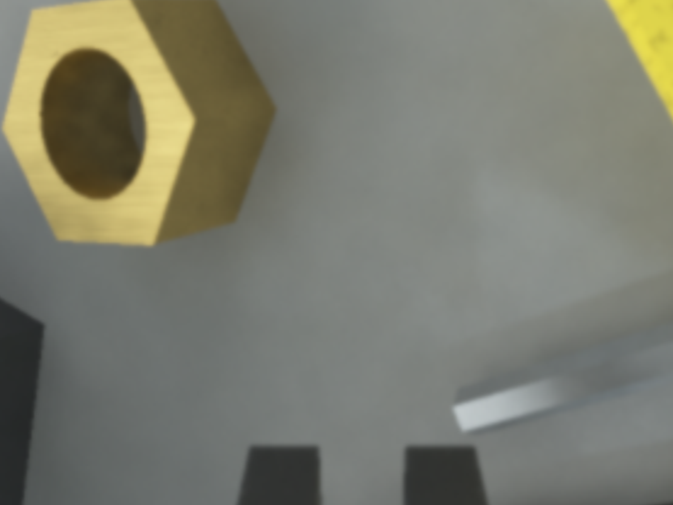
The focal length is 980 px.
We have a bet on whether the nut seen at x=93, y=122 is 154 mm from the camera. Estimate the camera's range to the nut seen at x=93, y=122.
173 mm
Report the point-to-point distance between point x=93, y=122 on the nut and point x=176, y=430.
60 mm
